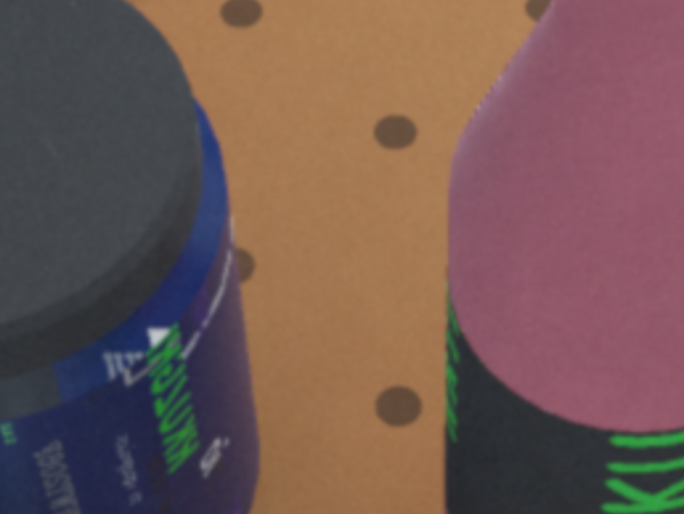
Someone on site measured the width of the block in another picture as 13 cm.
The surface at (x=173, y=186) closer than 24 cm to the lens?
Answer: No
